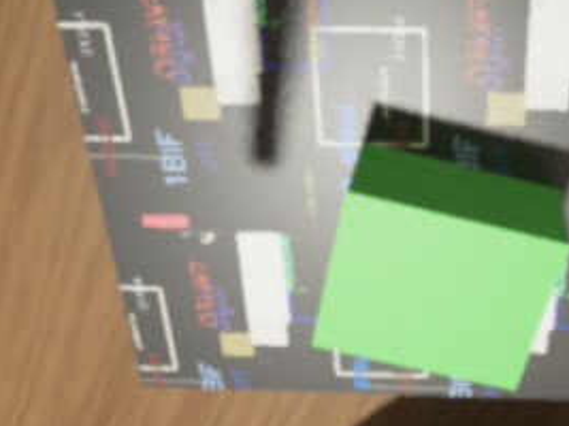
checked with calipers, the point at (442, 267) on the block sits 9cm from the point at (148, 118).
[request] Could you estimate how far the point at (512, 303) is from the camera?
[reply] The depth is 20cm.
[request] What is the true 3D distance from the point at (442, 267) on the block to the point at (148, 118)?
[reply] The answer is 9cm.
